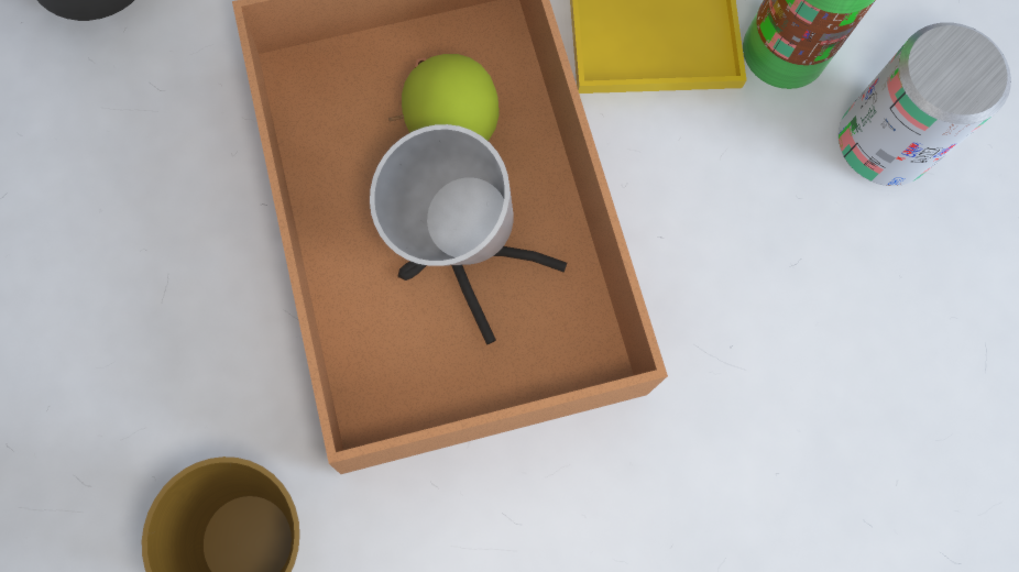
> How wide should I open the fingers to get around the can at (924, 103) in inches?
2.6 inches
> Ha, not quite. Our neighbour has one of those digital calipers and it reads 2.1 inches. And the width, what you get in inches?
2.1 inches
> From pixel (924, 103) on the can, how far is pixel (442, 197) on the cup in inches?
9.7 inches
